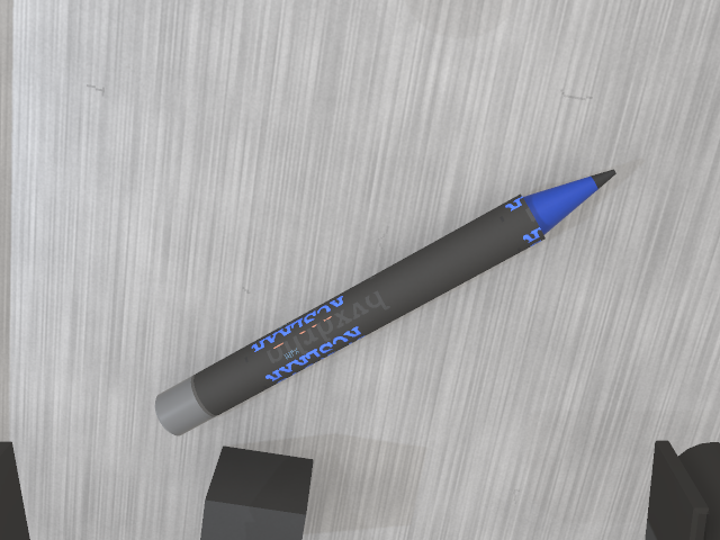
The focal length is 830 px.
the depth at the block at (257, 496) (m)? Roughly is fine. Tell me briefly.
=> Around 0.24 m.
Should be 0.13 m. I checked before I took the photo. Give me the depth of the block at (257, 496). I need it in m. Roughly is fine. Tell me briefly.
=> It's 0.13 m away.
